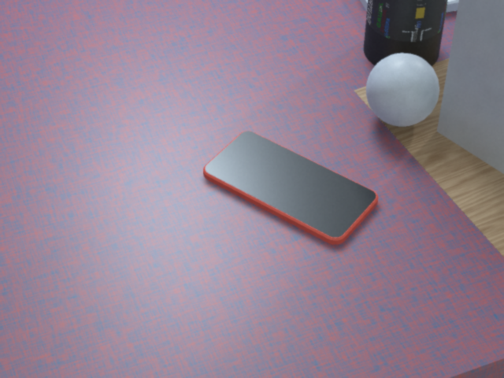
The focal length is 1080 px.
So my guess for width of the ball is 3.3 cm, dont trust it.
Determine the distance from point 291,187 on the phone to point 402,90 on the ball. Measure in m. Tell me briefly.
approx 0.133 m

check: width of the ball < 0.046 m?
No

